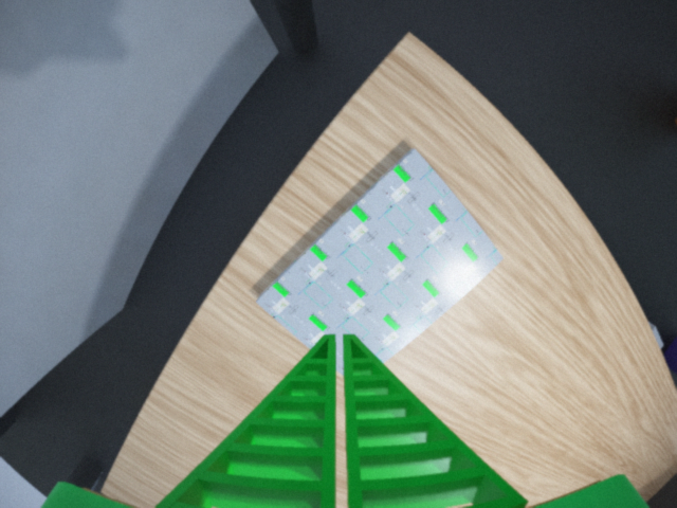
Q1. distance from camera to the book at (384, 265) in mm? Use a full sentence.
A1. The camera is separated from the book at (384, 265) by 364 millimetres.

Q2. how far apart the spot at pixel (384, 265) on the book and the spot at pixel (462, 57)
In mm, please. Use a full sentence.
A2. Going straight from the spot at pixel (384, 265) on the book to the spot at pixel (462, 57) covers 984 millimetres.

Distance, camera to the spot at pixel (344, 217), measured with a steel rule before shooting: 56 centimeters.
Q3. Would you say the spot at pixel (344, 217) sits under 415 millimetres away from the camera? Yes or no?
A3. No.

